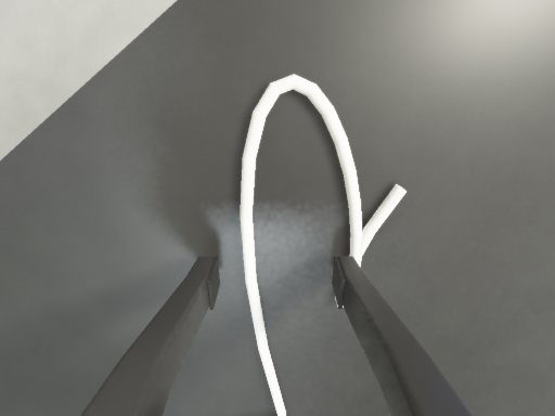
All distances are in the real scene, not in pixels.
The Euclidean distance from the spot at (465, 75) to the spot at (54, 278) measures 0.219 metres.
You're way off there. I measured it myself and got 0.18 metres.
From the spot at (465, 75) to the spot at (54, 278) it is 0.18 metres.
